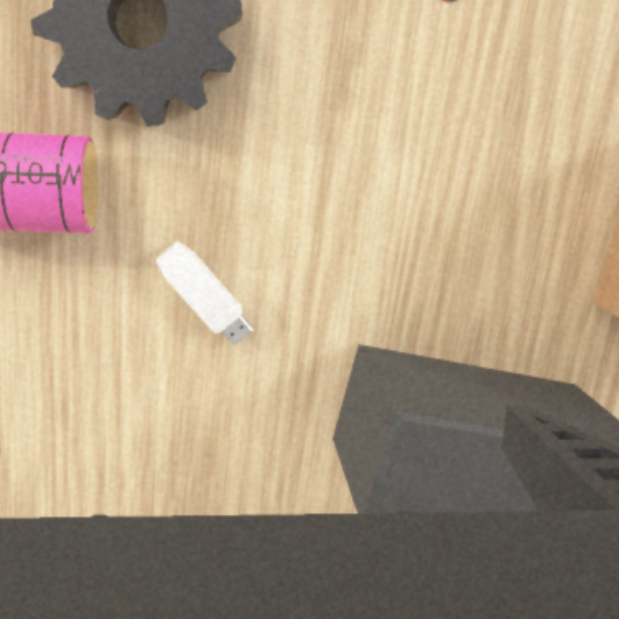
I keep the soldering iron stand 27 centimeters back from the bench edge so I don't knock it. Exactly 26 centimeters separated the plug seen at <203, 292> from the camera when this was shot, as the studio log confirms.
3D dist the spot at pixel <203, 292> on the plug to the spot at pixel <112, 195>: 5.1 centimeters
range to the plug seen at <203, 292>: 26 centimeters
